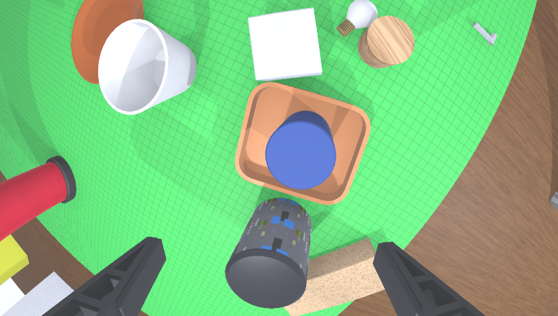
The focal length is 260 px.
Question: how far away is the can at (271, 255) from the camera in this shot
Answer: It's roughly 195mm from the lens.

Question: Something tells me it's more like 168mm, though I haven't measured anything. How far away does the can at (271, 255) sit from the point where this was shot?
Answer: Depth: 195mm.

